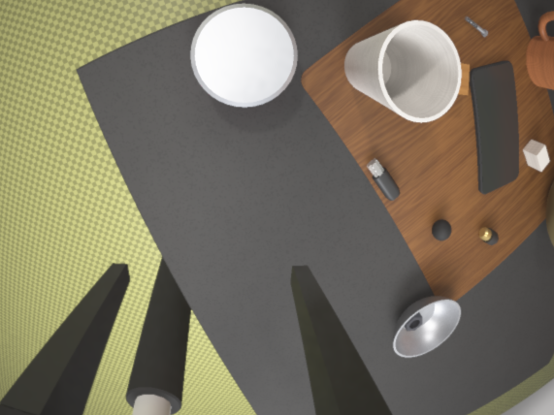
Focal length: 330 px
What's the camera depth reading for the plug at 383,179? Roughly 323 millimeters from the viewpoint.
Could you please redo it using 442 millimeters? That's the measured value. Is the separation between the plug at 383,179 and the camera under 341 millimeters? no
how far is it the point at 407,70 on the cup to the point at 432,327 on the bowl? I get 503 millimeters.
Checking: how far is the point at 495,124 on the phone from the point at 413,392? It comes to 694 millimeters.
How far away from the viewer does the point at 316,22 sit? It's 360 millimeters away.
